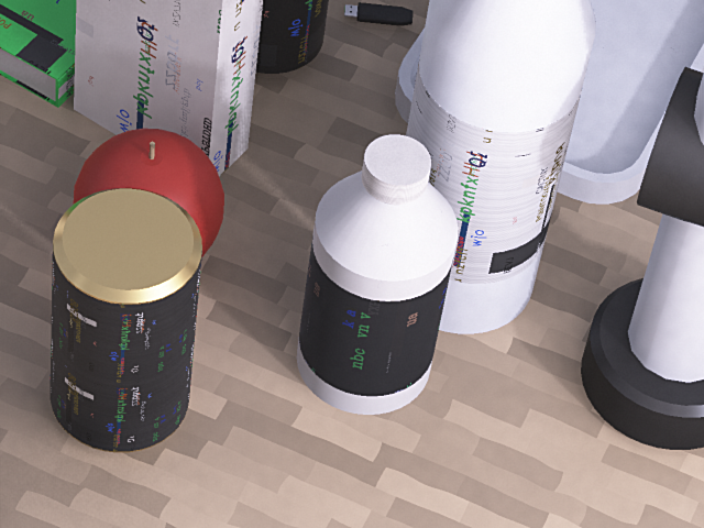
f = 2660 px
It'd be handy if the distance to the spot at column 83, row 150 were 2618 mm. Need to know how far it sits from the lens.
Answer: 1363 mm
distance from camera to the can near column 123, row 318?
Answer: 1163 mm
